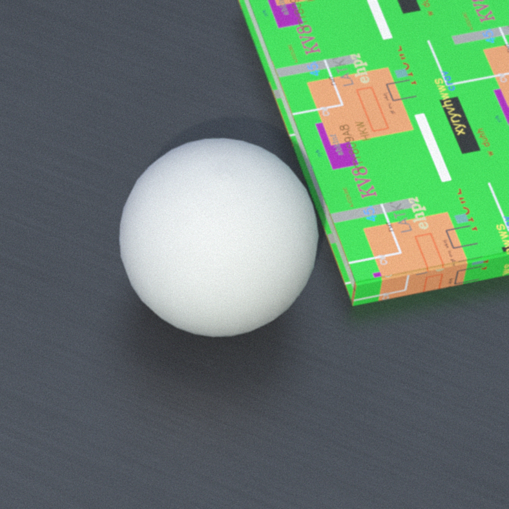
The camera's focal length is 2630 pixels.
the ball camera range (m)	0.854
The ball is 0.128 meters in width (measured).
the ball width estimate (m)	0.128
